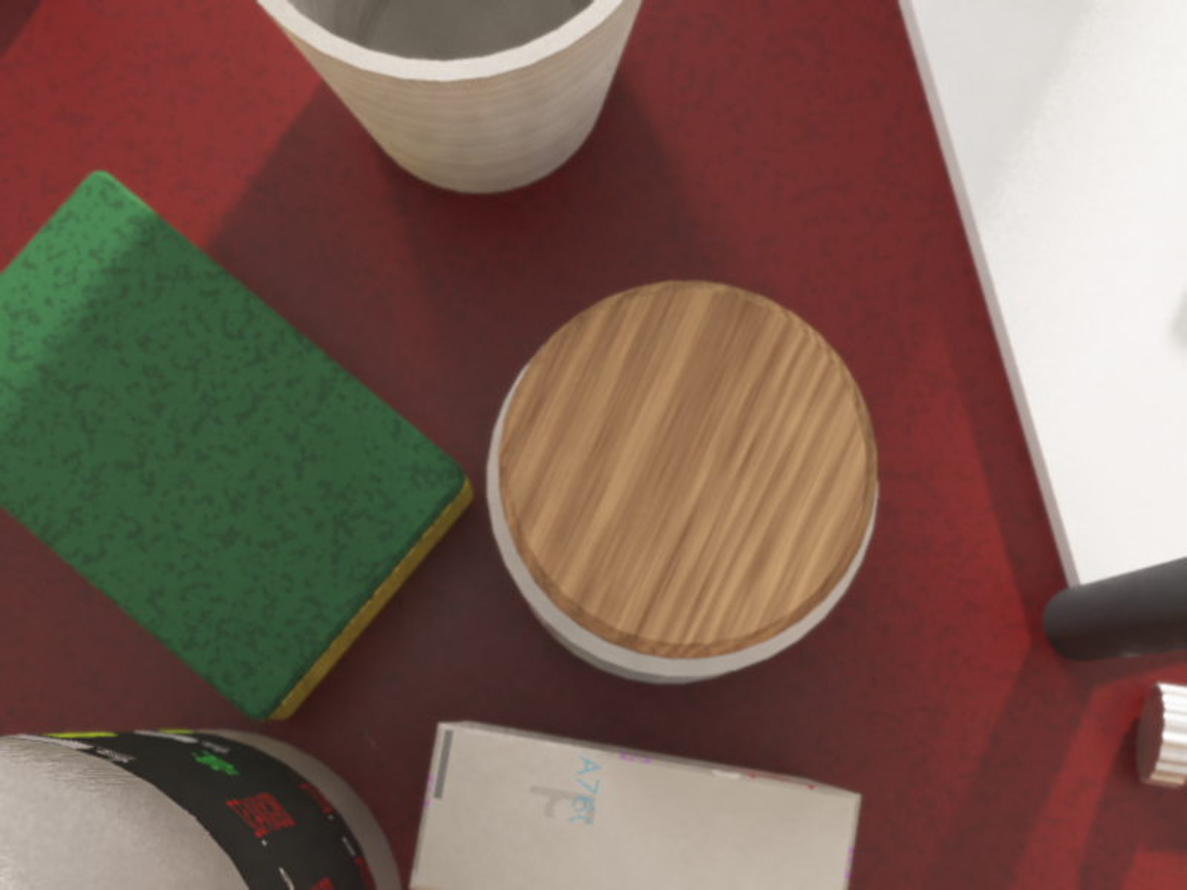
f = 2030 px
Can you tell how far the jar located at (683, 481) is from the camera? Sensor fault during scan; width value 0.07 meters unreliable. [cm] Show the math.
Physical size ≈ 6.3 cm
Edge pixels: (501, 547), (867, 410)
Size in the image = √((867 − 501)² + (547 − 410)²) = 391 px
Depth = focal length × physical size / size in the image = 2030 × 6.3 / 391 = 32.7 cm
